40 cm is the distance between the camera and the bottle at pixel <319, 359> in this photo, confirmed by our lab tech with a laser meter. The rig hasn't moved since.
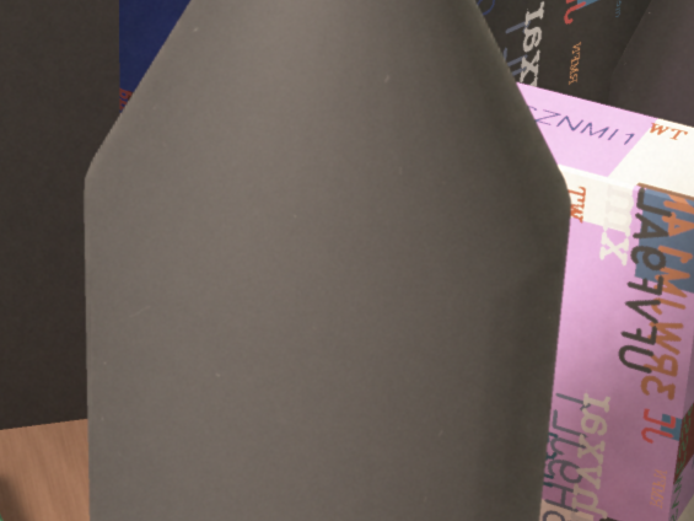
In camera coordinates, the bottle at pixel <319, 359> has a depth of 40 cm.
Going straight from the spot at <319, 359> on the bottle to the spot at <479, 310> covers 3 cm.
